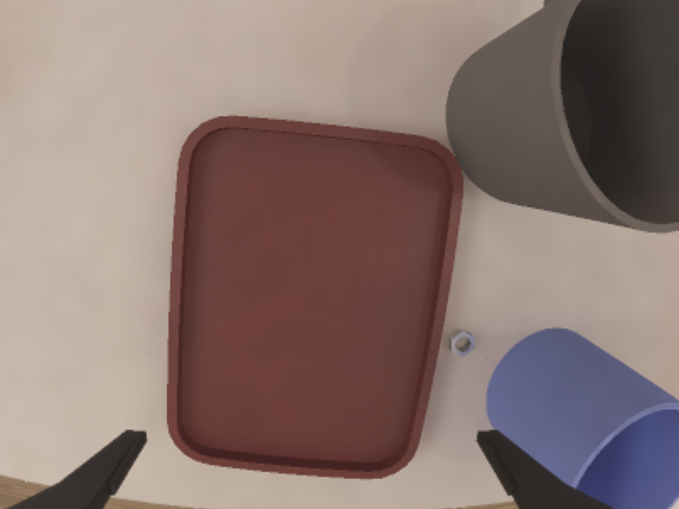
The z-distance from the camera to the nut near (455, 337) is 25.4 centimetres.
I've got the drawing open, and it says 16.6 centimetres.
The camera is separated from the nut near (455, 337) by 16.6 centimetres.
